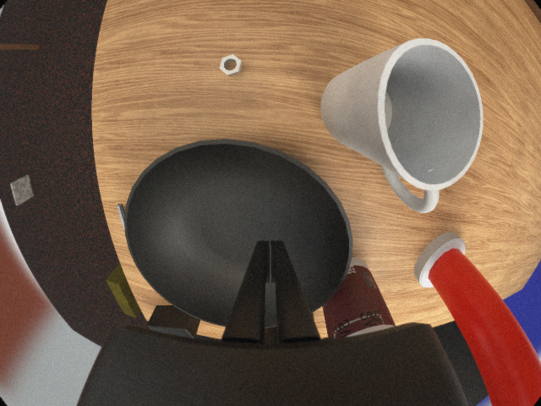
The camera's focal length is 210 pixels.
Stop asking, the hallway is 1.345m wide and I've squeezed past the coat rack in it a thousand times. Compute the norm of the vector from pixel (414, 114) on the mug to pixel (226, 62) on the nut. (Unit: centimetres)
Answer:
15.3 cm
